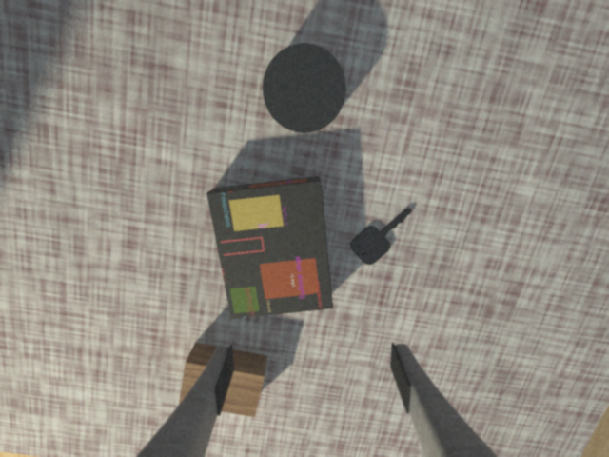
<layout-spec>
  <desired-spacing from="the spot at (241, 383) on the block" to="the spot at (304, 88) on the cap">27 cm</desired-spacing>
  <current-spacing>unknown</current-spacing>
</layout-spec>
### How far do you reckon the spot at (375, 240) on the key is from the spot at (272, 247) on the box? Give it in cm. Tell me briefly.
About 8.3 cm.

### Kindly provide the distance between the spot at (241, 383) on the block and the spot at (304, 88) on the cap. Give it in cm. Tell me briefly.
23.5 cm or so.

